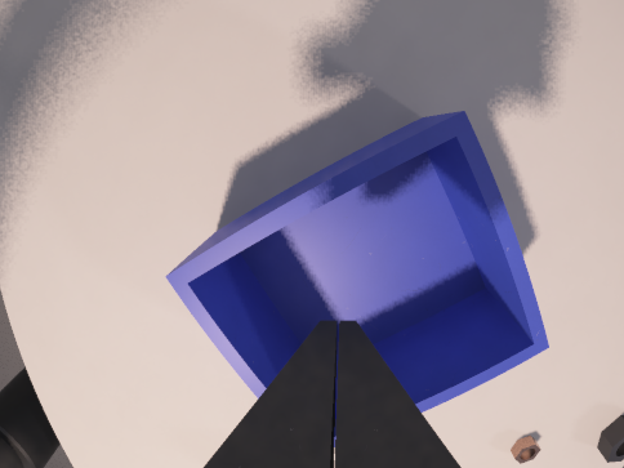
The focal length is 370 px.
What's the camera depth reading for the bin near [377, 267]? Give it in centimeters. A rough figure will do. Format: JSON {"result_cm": 18}
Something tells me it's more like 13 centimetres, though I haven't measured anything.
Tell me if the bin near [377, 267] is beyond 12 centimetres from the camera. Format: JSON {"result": true}
